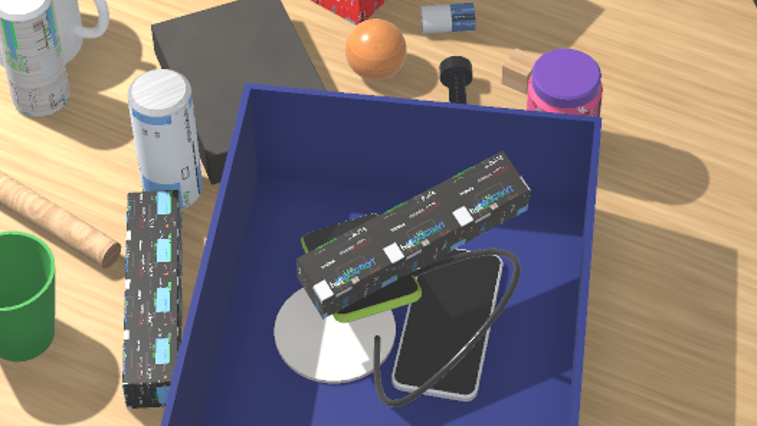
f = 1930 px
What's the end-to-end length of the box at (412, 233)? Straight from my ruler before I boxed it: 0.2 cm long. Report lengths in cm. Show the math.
0.2 cm can't be right, so I'll go by the picture.
Distance ≈ 152.4 cm
Endpoints: (306, 290), (521, 177)
Apparent size = √((521 - 306)² + (290 - 177)²) = 243 px
Physical size = distance × apparent size / focal length = 152.4 × 243 / 1930 = 19.2 cm
